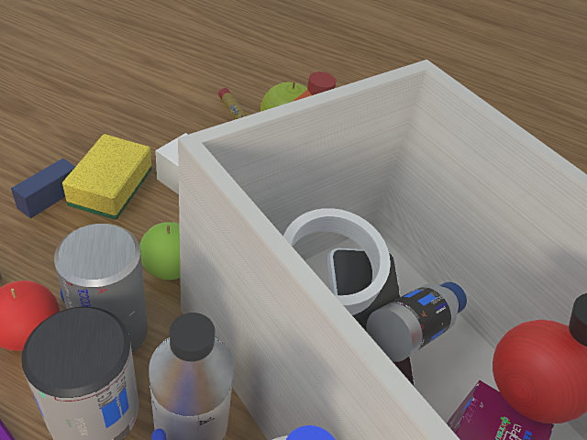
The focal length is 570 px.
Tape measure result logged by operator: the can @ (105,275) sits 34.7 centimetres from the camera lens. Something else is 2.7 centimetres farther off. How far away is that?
37.4 centimetres
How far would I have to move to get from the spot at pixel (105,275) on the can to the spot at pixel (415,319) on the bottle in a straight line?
19.5 centimetres
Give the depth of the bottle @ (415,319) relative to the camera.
35.9 centimetres
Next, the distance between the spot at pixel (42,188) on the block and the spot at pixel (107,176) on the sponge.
5.4 centimetres
